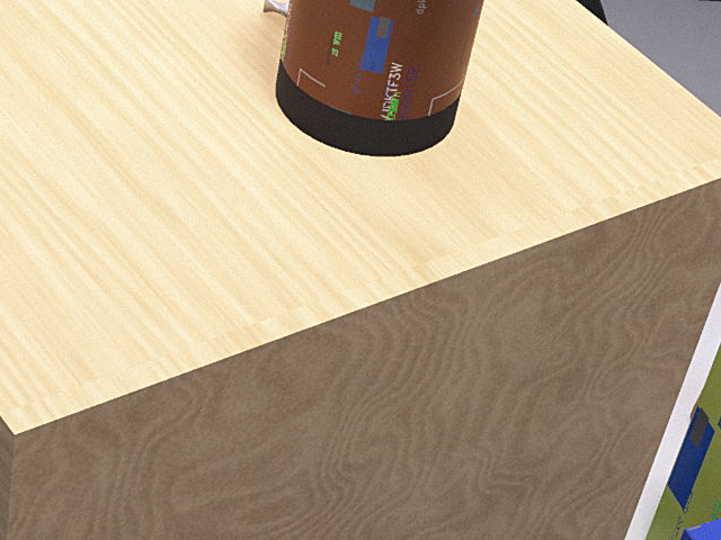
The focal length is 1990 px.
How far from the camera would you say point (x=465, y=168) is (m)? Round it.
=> 0.65
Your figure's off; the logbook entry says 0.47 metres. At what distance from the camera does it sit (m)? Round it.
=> 0.47
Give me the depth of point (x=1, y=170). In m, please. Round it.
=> 0.44
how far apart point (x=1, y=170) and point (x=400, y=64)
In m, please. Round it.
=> 0.09
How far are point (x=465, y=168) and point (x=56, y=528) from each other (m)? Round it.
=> 0.13
